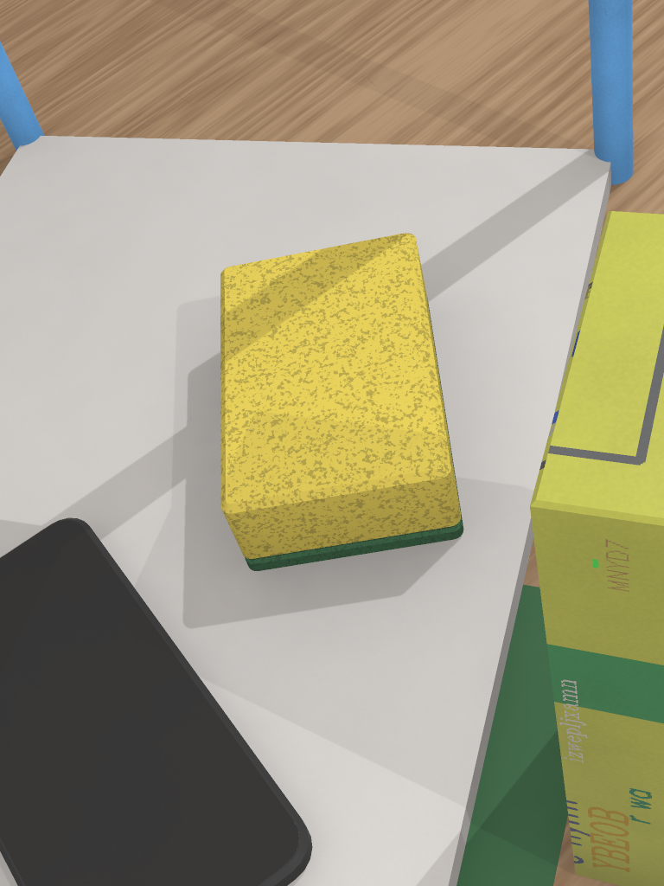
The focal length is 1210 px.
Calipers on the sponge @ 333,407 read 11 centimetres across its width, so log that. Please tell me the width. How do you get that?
Physical size = 11.0 cm (from the question)
Answer: 11.0 cm
